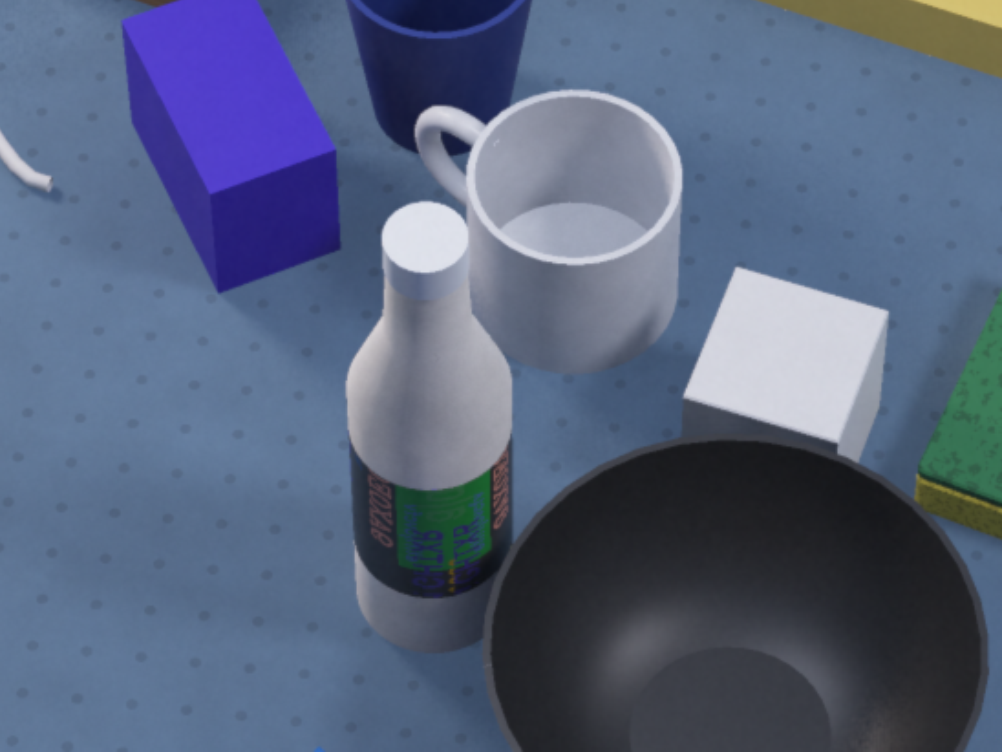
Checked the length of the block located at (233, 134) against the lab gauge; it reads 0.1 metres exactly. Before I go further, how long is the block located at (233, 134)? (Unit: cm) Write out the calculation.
True size = 10.0 cm (your figure)
No estimate is needed, so the answer is 10.0 cm.
